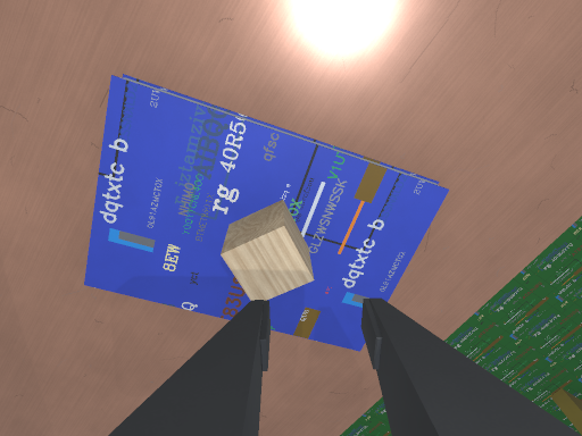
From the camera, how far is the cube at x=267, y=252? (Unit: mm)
196 mm or so.
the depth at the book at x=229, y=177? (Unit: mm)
Looks like 218 mm.
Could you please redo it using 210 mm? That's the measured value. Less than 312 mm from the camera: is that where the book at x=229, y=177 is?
yes
